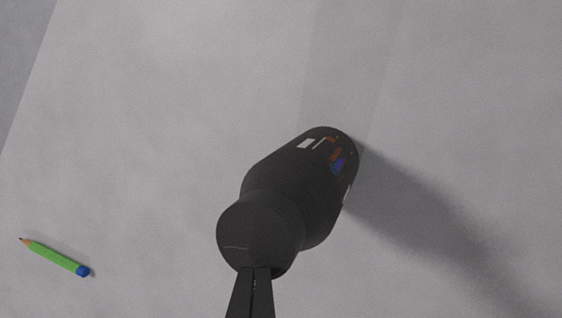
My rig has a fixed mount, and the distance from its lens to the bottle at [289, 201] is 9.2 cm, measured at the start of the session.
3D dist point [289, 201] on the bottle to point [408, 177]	8.7 cm.
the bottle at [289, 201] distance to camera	9.2 cm.
